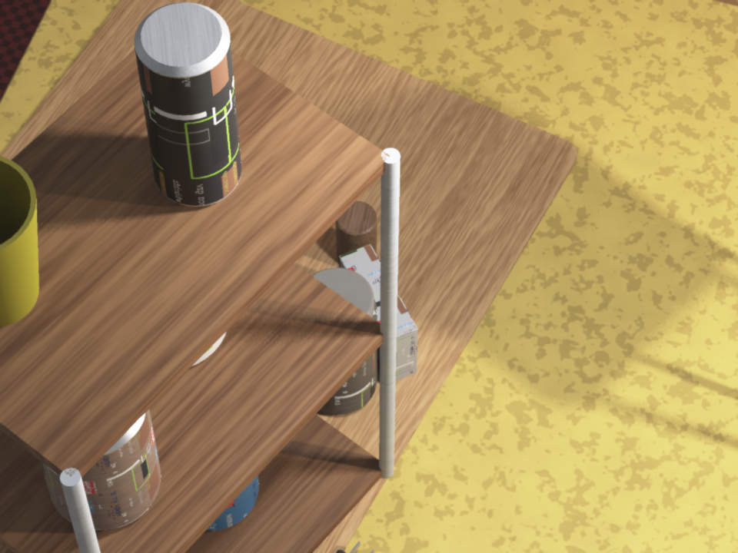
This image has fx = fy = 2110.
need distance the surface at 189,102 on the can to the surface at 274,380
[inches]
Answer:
12.4
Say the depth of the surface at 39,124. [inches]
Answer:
71.8
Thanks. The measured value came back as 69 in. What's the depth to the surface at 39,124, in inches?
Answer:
69
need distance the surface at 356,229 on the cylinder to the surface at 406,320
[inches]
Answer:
3.8
